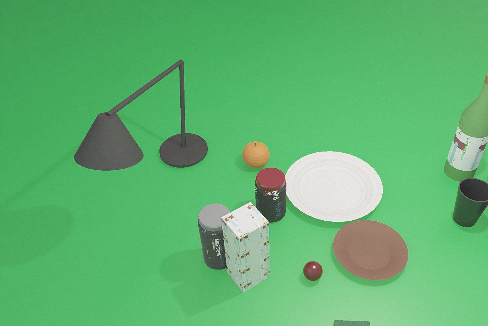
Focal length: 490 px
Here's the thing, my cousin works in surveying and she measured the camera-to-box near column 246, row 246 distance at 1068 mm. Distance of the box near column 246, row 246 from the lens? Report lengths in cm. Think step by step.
Distance ≈ 106.8 cm (given)
No estimate is needed, so the answer is 106.8 cm.
